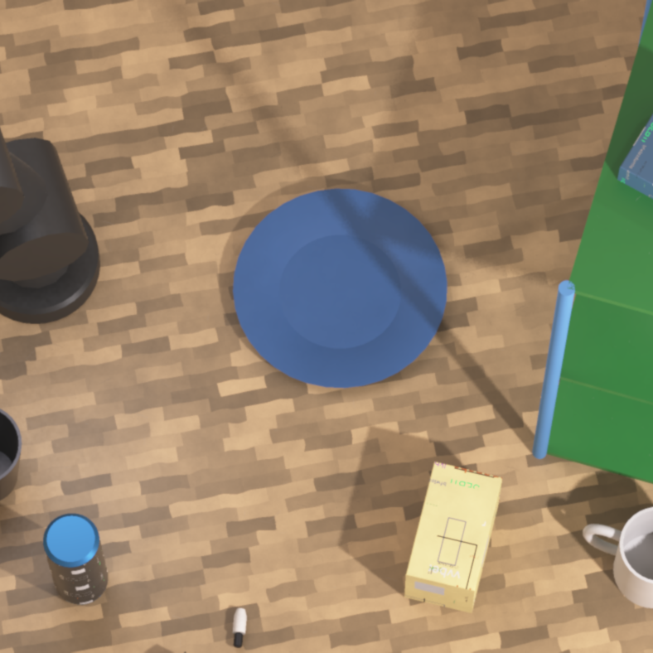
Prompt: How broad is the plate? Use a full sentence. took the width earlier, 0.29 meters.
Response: The true width of the plate is 0.29 meters.

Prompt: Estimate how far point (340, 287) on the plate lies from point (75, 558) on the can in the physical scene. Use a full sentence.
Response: In the real scene, point (75, 558) on the can and point (340, 287) on the plate are separated by 0.58 meters, point to point.

